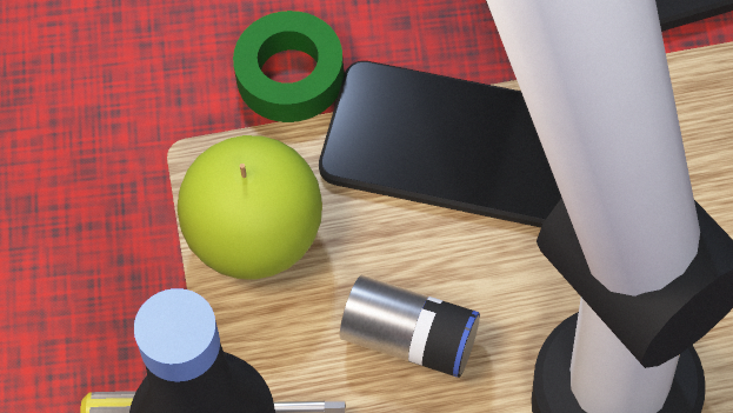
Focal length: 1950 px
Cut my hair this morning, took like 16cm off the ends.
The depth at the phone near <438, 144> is 100cm.
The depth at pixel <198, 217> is 94cm.
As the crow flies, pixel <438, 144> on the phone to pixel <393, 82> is 4cm.
